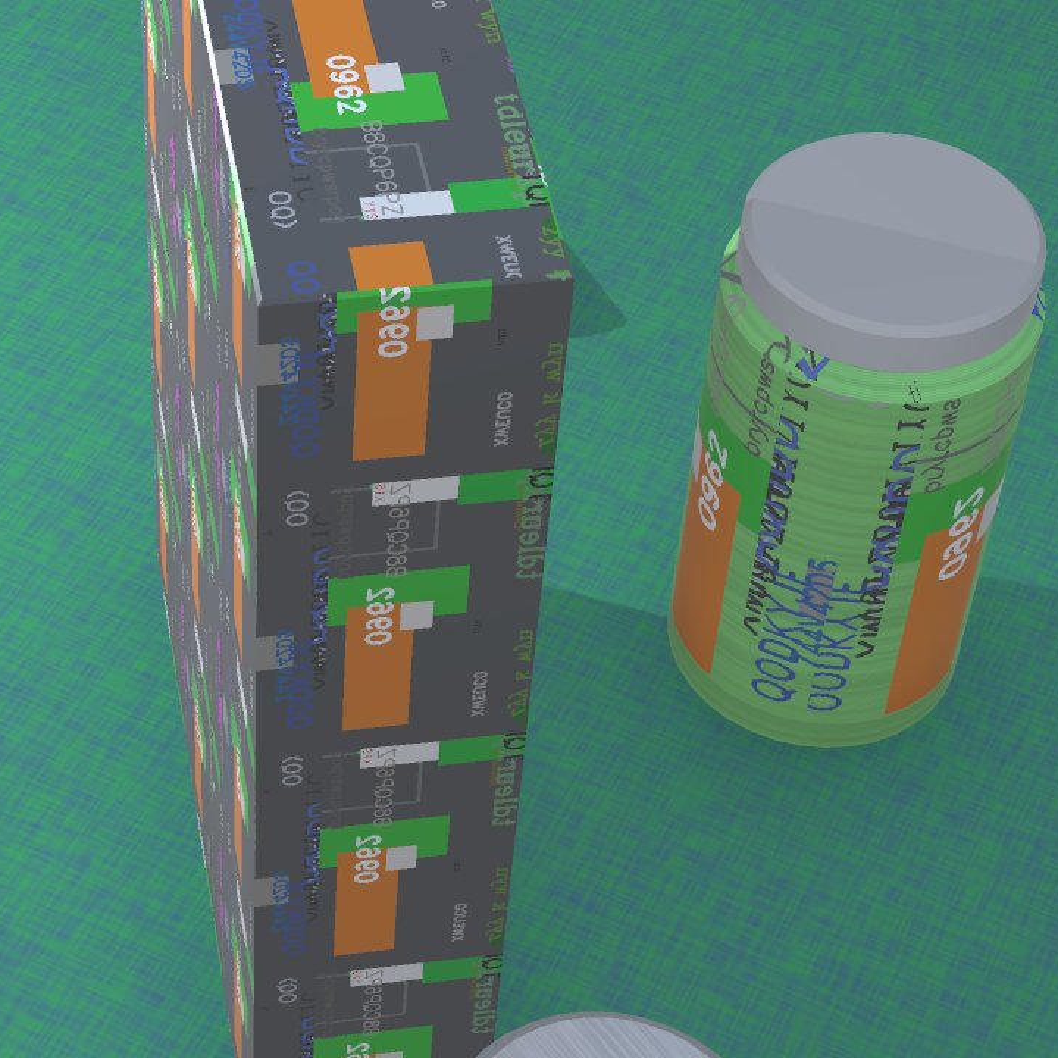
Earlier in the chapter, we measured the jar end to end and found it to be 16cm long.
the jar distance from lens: 72.6cm
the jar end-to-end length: 16cm
